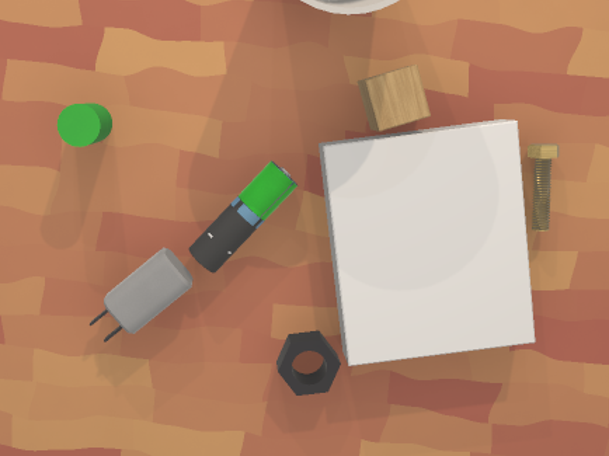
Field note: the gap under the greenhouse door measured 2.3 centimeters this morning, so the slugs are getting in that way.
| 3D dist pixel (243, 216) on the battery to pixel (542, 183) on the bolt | 17.2 centimeters |
